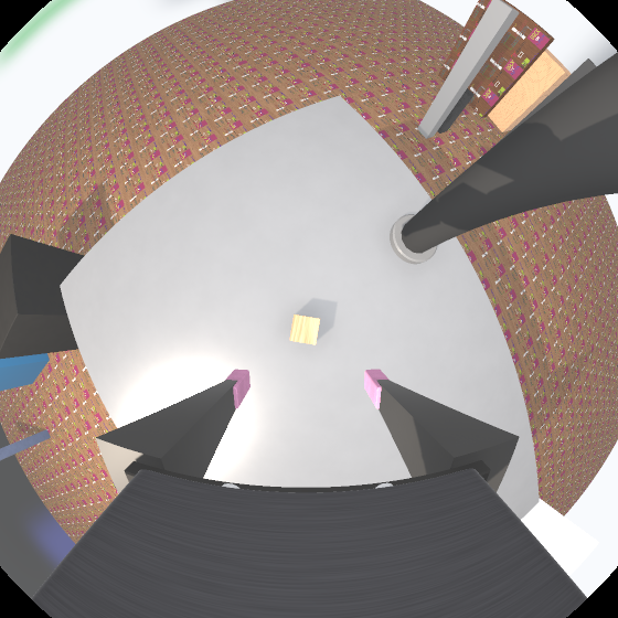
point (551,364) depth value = 132.7 cm
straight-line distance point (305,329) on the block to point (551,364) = 224.9 cm
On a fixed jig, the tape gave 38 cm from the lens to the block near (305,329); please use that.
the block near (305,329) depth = 38 cm
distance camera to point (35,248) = 70 cm
